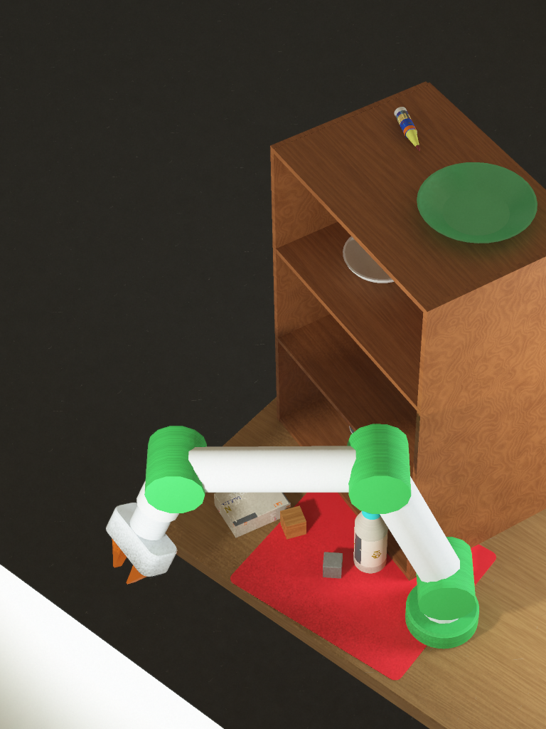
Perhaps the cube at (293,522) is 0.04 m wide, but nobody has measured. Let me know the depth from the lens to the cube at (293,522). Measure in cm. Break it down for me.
Real span ≈ 3.7 cm
Edge pixels: (281, 525), (305, 519)
Apparent span = √((305 − 281)² + (525 − 519)²) = 25 px
Focal length ≈ 1750 px
Depth = focal length × real span / apparent span = 1750 × 3.7 / 25 = 259.0 cm
